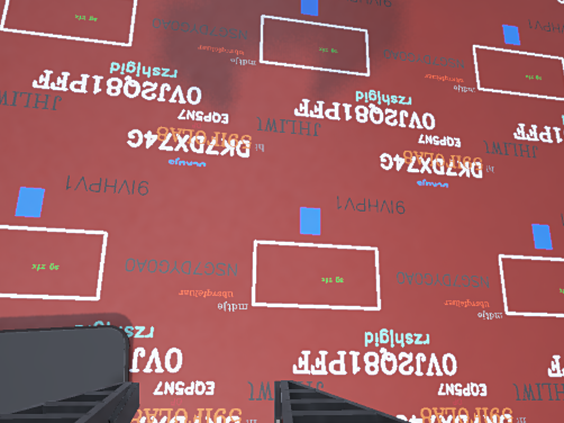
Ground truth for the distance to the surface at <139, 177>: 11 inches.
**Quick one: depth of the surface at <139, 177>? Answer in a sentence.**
It's 11 inches, as stated.

